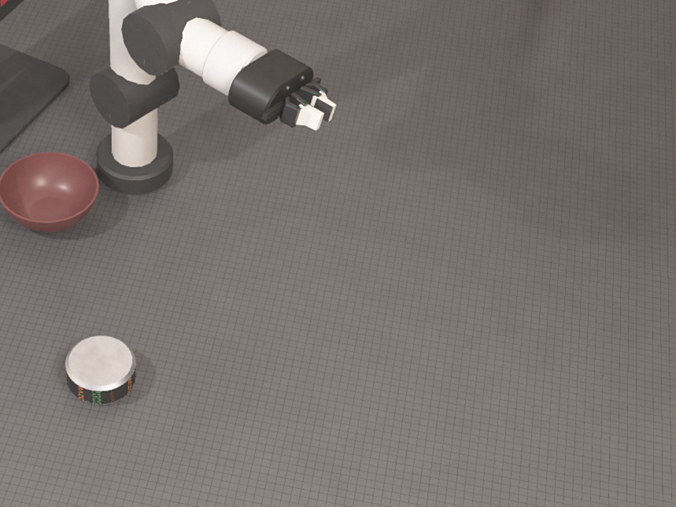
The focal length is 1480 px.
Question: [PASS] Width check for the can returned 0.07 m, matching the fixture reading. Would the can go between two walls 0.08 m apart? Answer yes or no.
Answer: yes

